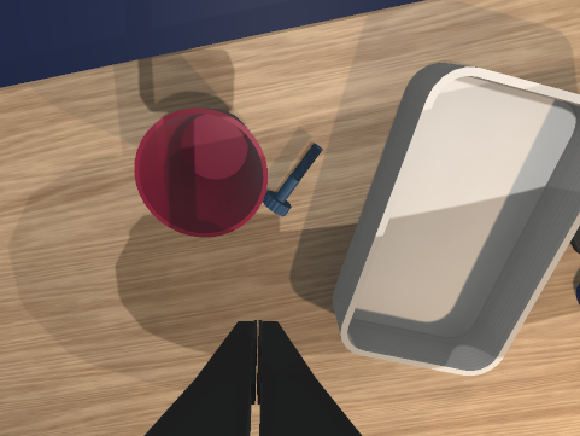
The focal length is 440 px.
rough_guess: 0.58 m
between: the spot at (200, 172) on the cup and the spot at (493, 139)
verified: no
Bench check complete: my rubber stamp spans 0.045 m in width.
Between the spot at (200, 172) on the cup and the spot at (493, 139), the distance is 0.239 m.
